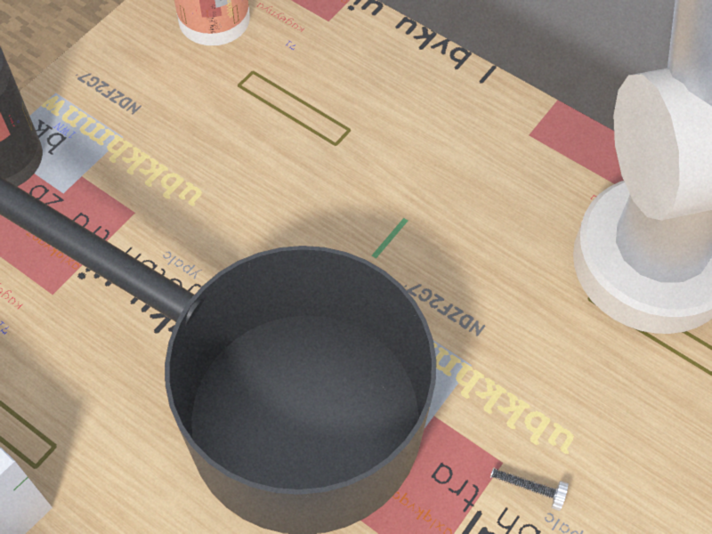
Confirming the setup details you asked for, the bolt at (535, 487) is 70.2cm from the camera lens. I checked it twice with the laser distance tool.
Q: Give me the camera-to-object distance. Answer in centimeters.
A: 70.2cm.
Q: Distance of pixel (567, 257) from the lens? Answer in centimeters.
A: 80.5cm.
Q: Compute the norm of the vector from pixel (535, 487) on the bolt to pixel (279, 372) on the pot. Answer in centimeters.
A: 19.5cm.
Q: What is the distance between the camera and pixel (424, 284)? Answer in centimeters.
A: 79.2cm.
